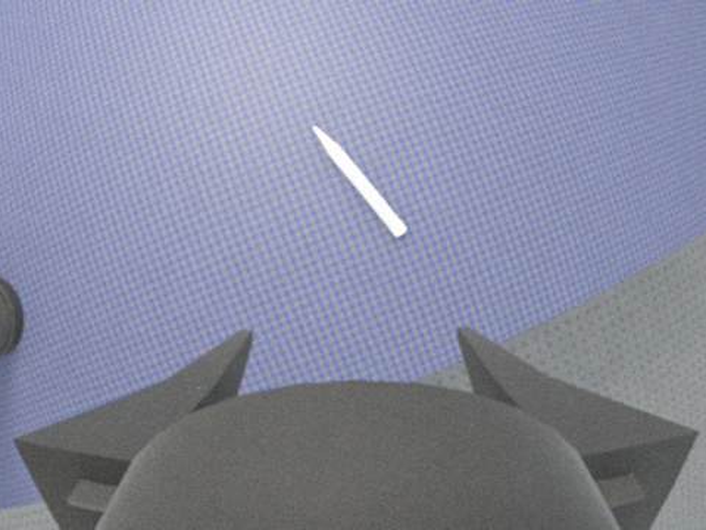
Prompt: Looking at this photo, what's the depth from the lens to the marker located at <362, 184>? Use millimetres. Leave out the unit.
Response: 402

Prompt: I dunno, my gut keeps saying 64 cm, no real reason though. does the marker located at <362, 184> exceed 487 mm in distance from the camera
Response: No

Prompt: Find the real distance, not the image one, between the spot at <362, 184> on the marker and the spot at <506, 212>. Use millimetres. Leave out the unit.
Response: 144

